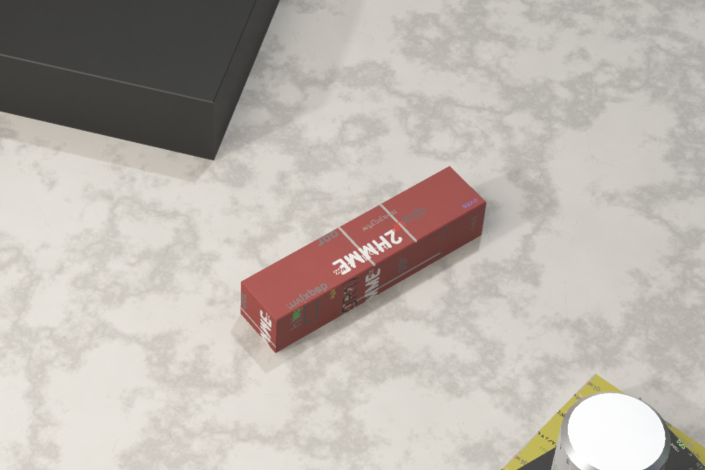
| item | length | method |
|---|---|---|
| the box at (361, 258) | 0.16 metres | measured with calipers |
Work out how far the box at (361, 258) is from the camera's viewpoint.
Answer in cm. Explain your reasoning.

Physical span: about 16.0 cm (your figure)
Endpoints: (249, 322), (476, 192)
Apparent span = sqrt((476 - 249)^2 + (322 - 192)^2) = 262 px
Focal length: about 2100 px
Distance = focal length * physical span / apparent span = 2100 * 16.0 / 262 = 128.2 cm
